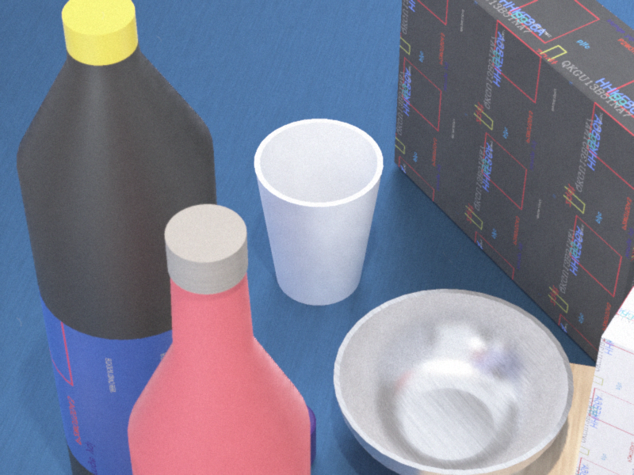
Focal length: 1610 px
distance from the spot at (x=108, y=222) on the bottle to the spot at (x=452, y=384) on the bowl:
29.6 centimeters
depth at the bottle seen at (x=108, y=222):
69.2 centimeters
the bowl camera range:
92 centimeters
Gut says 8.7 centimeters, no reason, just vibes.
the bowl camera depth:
92 centimeters
